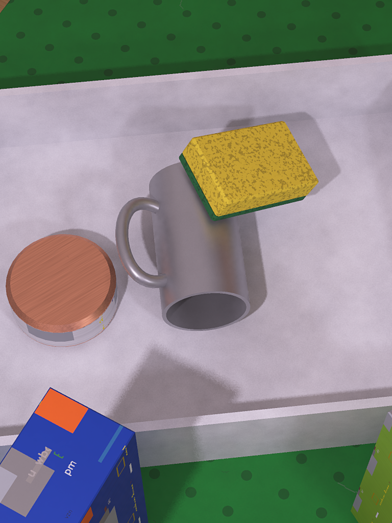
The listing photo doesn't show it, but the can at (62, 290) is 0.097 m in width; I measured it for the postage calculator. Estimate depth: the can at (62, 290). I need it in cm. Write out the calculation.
Real size = 9.7 cm, as given
Opposite edges: (10, 307), (114, 273)
Size in the image = √((114 - 10)² + (307 - 273)²) = 109 px
Focal length ≈ 1190 px
Depth = focal length · real size / size in the image = 1190 · 9.7 / 109 = 105.9 cm
